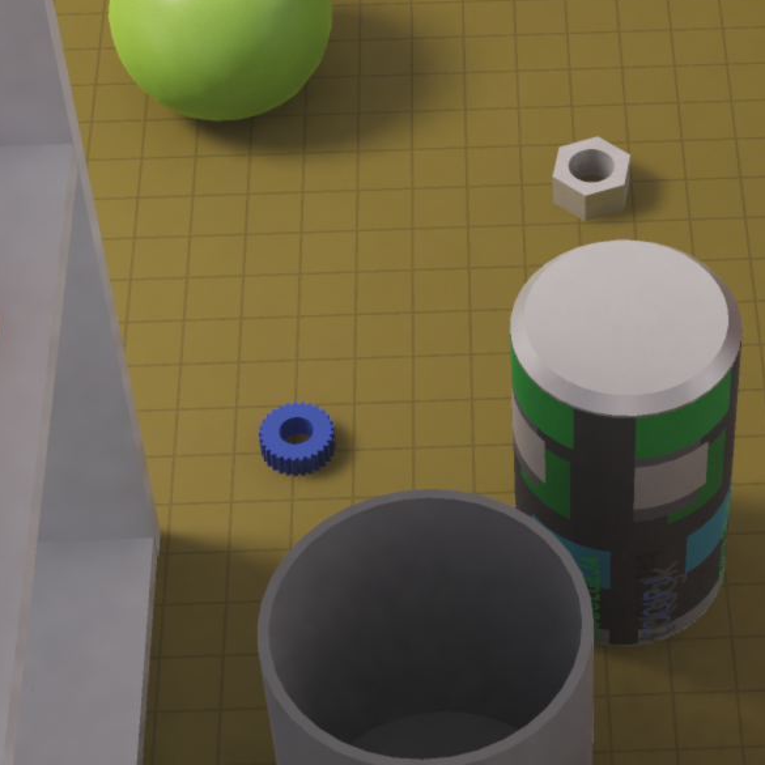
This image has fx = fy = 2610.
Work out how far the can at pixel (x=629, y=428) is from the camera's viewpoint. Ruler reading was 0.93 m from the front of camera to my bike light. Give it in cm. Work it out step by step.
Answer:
Actual span ≈ 6.3 cm
Edges: (514, 443), (732, 443)
Apparent span = 732 − 514 = 218 px
Depth = focal length × actual span ÷ apparent span = 2610 × 6.3 ÷ 218 = 75.4 cm
